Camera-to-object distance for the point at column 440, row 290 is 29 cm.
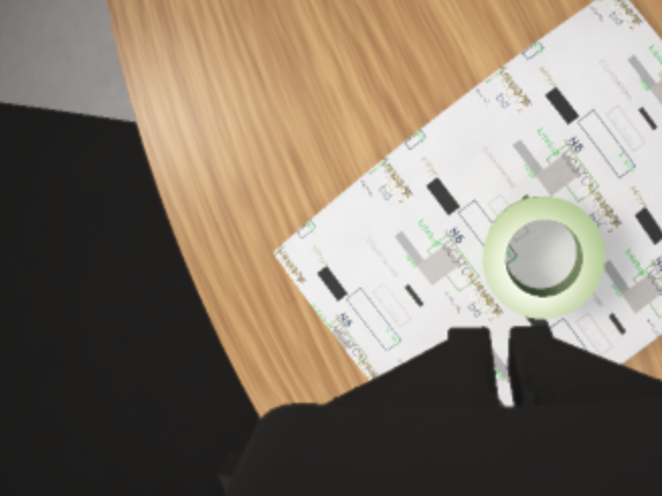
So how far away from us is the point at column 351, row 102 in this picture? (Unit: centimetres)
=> 31.1 cm
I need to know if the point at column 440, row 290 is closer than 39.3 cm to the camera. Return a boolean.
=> true
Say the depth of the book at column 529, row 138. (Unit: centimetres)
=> 26.2 cm
